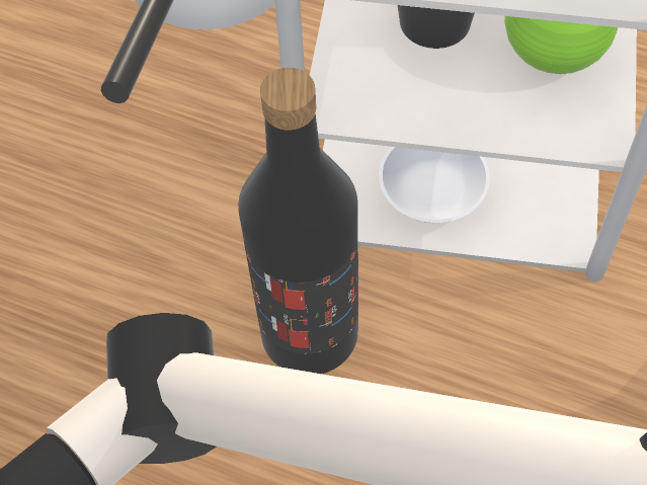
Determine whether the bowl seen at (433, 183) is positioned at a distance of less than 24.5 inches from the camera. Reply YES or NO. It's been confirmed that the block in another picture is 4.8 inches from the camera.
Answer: NO
